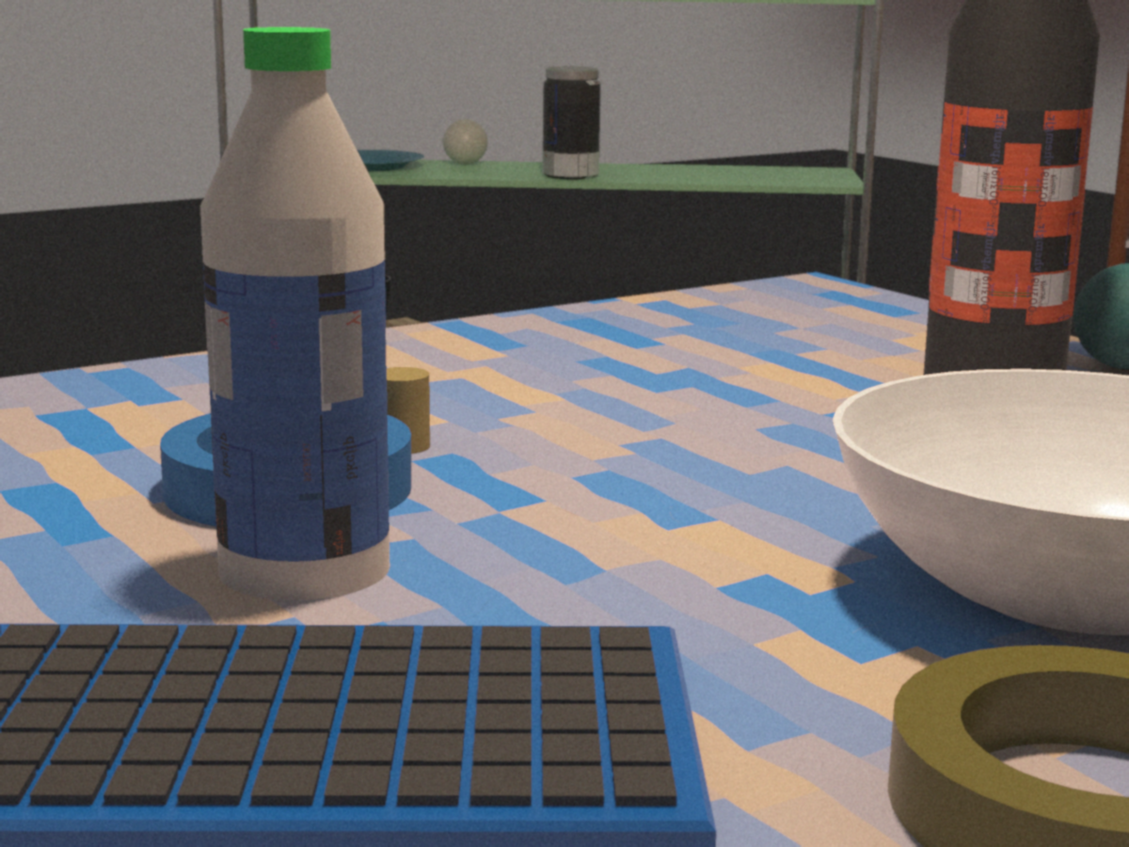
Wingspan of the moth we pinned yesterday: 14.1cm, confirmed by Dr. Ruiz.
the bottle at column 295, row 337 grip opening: 6.3cm
